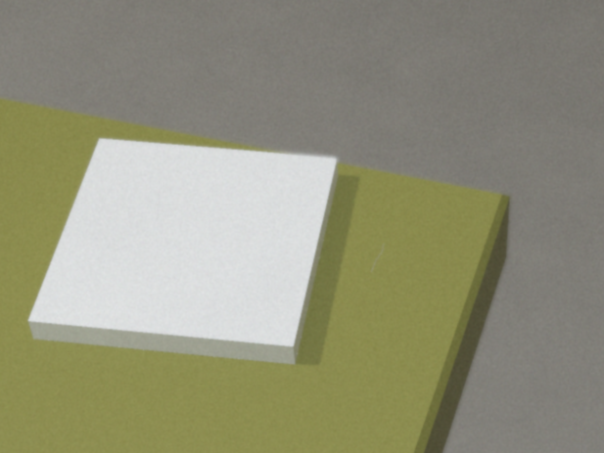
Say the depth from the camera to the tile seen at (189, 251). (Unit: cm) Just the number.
40.9

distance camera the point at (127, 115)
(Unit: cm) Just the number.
141.9

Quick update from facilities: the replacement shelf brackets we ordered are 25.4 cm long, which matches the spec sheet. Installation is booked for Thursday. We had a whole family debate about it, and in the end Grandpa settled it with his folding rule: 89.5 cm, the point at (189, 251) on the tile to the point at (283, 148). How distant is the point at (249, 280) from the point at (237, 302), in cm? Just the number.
0.8

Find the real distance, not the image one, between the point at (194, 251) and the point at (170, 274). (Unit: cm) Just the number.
0.9

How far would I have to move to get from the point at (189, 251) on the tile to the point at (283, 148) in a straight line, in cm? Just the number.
89.5

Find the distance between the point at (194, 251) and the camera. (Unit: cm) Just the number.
37.6

